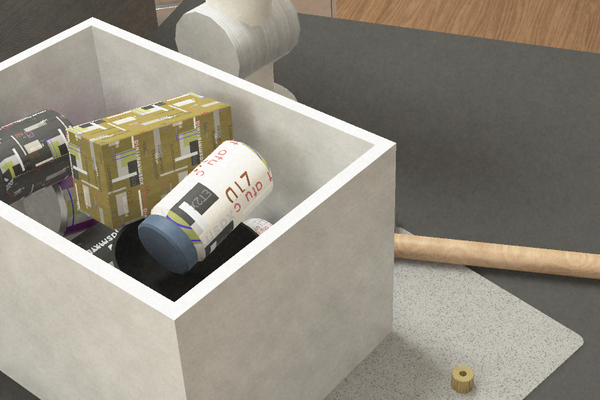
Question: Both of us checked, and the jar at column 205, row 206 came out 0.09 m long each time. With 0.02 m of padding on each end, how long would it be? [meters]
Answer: Going by the figure you gave, it's 0.13 m.

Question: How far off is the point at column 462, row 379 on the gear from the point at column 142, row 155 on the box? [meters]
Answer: The 3D distance between the point at column 142, row 155 on the box and the point at column 462, row 379 on the gear comes to 0.25 m.

